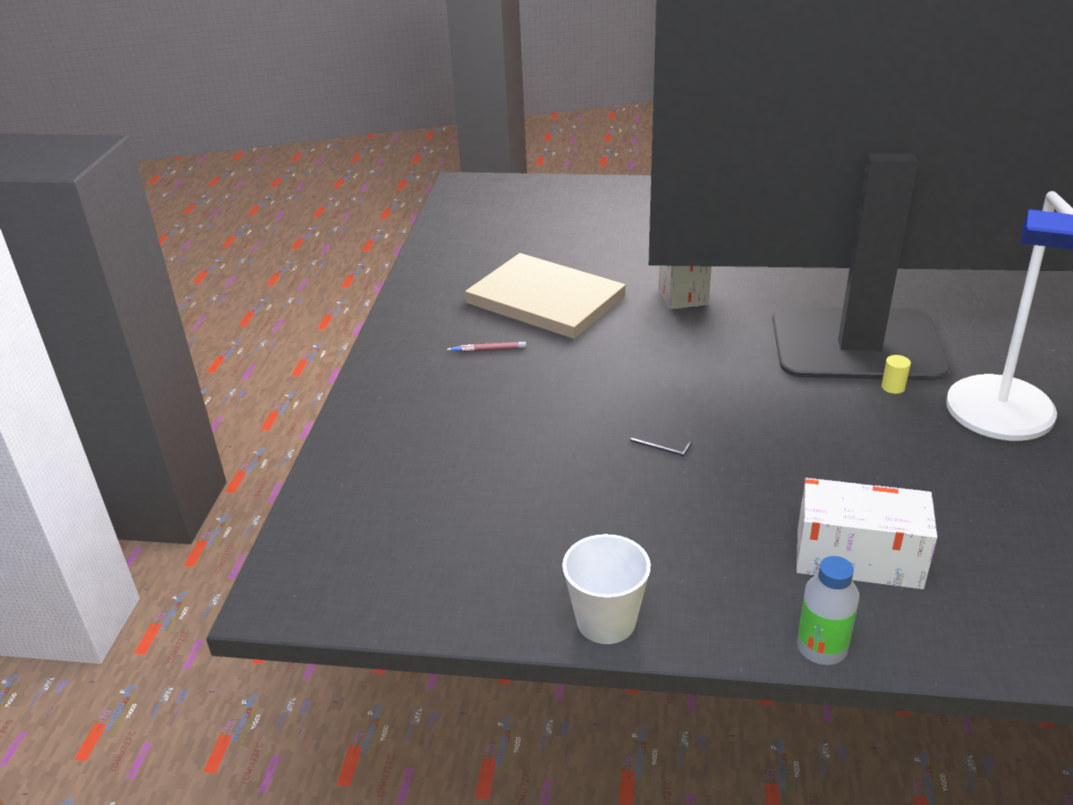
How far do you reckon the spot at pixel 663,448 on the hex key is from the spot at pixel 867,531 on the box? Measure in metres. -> Approx. 0.295 m.
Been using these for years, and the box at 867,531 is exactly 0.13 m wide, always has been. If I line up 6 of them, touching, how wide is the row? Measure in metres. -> 0.78 m.
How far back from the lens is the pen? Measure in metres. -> Approx. 1.424 m.
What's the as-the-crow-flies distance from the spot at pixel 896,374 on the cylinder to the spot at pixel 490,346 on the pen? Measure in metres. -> Approx. 0.535 m.
